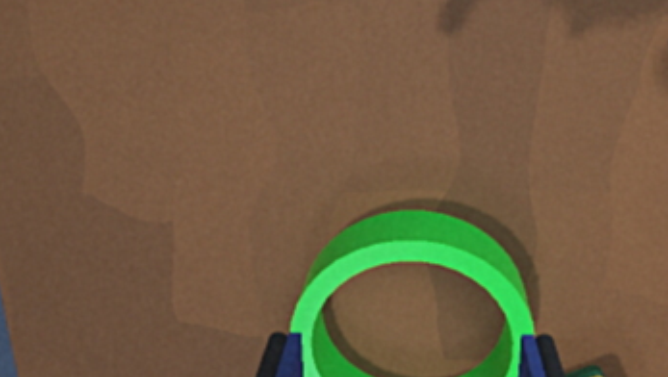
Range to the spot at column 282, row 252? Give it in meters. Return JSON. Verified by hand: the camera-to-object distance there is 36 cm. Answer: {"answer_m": 0.36}
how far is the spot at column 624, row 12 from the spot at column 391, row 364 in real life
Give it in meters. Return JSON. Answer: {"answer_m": 0.231}
